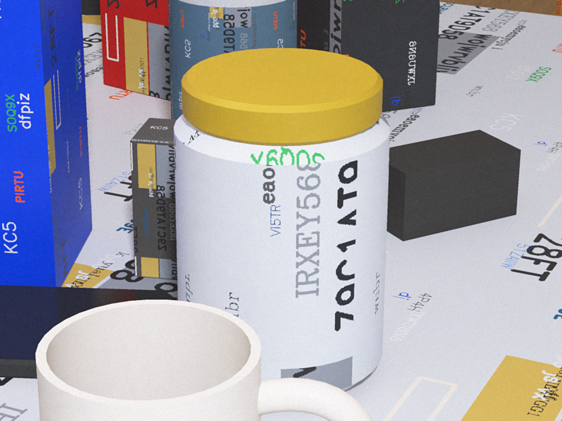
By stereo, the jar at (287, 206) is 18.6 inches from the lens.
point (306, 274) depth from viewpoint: 19 inches
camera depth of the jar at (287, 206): 18.6 inches
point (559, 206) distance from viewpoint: 26.4 inches
